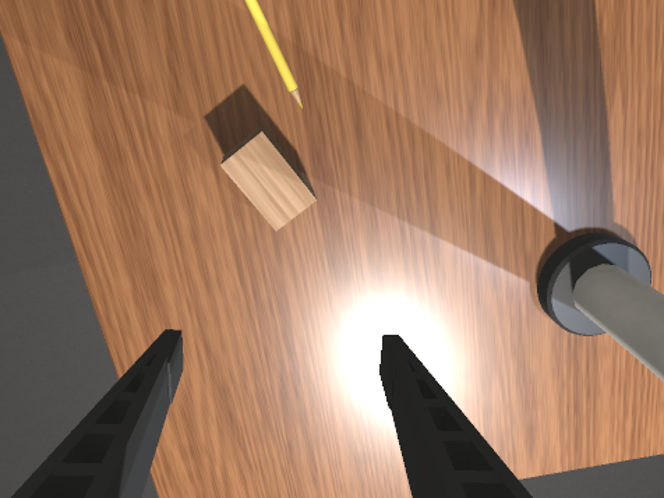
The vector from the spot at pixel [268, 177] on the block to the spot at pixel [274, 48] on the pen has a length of 0.093 m.
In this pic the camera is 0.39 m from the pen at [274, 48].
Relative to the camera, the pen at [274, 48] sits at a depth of 0.39 m.
